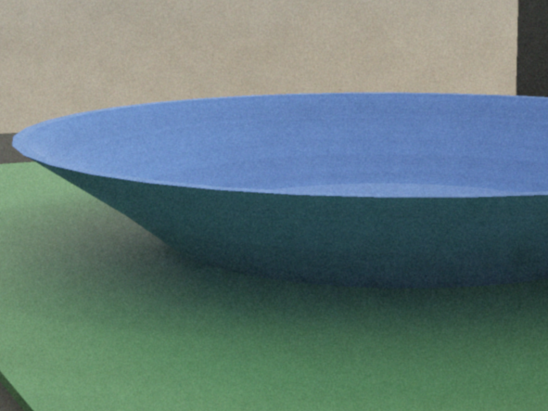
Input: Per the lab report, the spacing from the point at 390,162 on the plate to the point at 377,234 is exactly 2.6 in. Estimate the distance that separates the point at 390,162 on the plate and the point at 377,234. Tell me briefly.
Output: I get 2.6 in.
